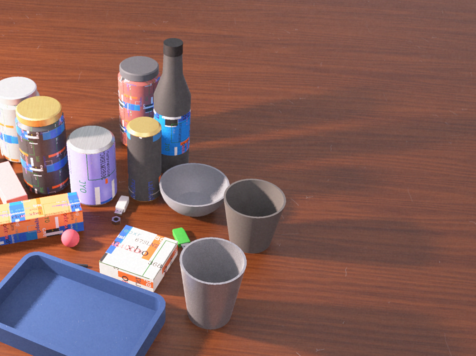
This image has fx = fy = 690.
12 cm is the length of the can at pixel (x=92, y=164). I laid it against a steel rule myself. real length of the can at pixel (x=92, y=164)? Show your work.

Physical span: about 12.0 cm (given)
There's nothing to calculate: the length is 12.0 cm.
